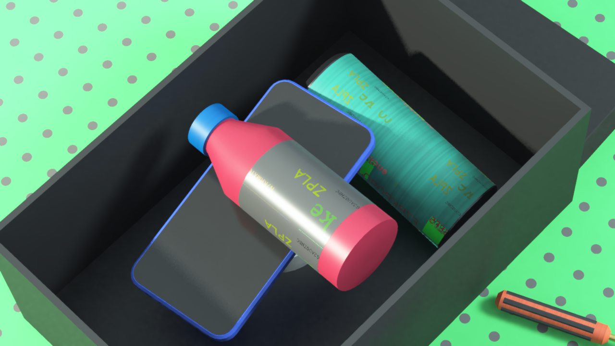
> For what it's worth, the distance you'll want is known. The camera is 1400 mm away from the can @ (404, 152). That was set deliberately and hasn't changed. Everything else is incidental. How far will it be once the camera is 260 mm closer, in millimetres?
1140 mm.
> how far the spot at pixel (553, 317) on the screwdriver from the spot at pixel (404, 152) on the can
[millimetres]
189 mm.
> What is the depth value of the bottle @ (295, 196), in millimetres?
1300 mm.
